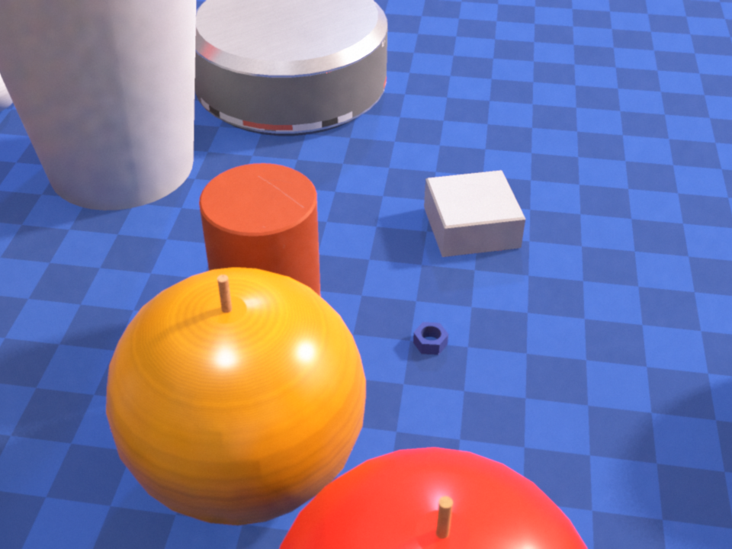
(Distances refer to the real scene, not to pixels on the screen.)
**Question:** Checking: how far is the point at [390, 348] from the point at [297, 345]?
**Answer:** approx. 8.2 cm

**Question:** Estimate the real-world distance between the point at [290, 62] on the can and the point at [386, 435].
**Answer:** approx. 16.3 cm

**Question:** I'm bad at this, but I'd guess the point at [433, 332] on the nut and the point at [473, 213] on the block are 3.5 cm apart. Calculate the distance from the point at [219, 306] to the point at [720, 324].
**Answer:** approx. 17.4 cm

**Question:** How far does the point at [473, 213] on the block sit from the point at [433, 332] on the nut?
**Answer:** approx. 5 cm

